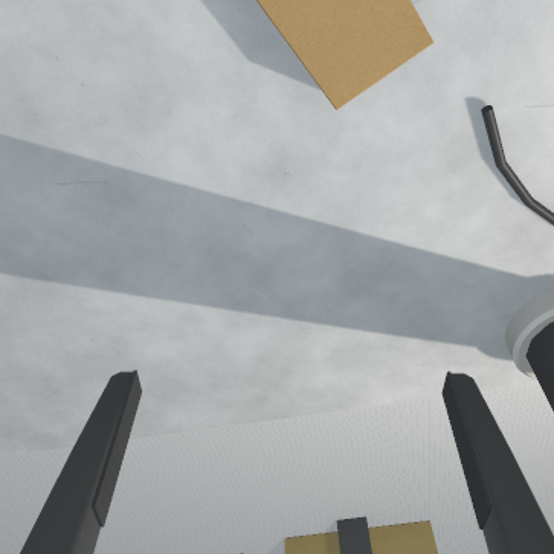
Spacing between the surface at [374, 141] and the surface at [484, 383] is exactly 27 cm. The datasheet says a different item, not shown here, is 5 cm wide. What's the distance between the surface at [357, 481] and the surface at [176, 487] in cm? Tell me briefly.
Straight line: 73.5 cm.
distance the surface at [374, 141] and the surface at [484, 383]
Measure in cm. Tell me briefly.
I'll go with the given 27 cm.
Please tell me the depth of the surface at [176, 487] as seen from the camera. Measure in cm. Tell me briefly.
222.8 cm from the camera.
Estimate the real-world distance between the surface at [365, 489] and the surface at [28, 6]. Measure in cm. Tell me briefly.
I get 230.7 cm.
